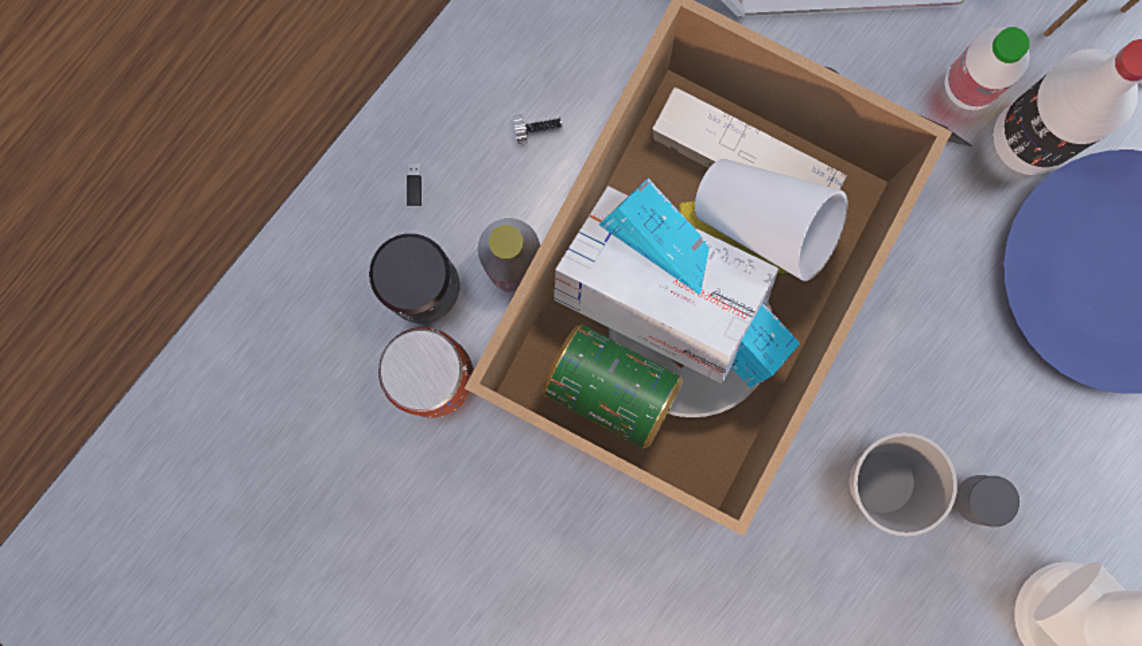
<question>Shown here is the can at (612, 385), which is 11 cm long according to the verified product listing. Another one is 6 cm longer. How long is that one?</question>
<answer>17 cm</answer>
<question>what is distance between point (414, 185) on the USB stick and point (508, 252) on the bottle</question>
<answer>roughly 20 cm</answer>
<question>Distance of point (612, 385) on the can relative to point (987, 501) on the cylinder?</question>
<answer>roughly 37 cm</answer>
